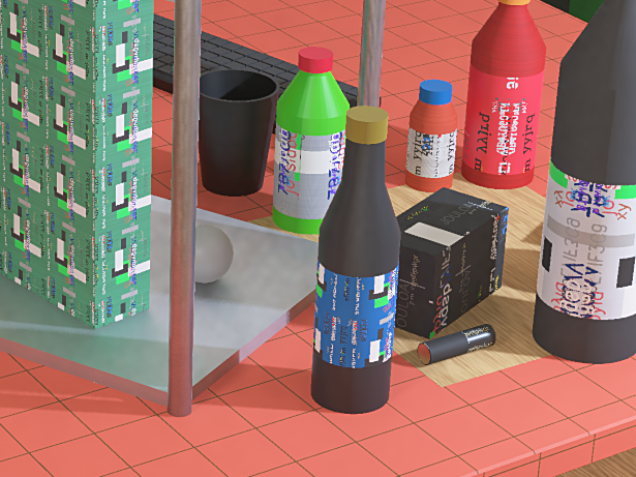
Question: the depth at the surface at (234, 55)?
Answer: approximately 218 cm

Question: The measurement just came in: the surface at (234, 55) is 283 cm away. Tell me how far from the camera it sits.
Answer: 283 cm

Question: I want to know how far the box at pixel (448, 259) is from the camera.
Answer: approximately 217 cm

